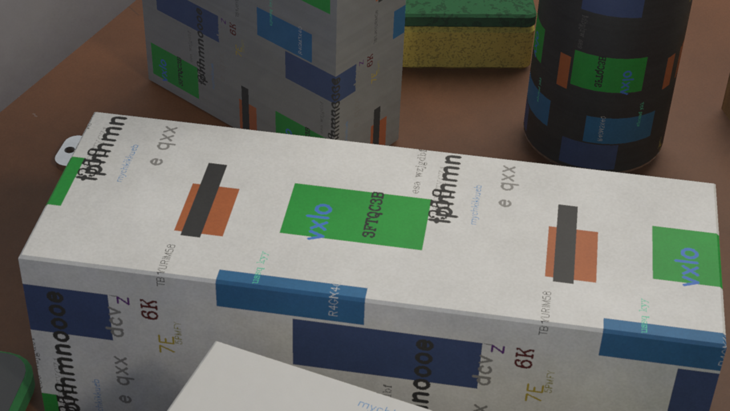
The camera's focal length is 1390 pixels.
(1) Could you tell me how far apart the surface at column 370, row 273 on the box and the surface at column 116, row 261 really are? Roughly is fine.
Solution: Around 0.07 meters
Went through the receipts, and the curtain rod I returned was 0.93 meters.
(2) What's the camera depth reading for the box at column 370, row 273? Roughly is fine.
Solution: Around 0.38 meters
